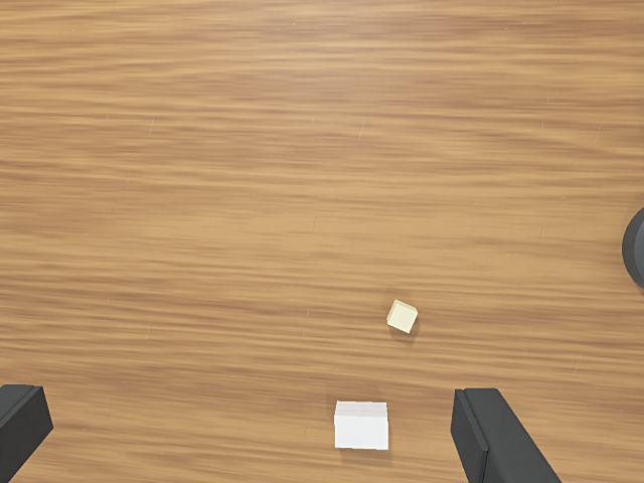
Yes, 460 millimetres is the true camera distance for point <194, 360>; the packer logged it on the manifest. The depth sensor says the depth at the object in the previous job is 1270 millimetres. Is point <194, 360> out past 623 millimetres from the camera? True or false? false
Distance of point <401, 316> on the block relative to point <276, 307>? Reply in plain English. 132 millimetres
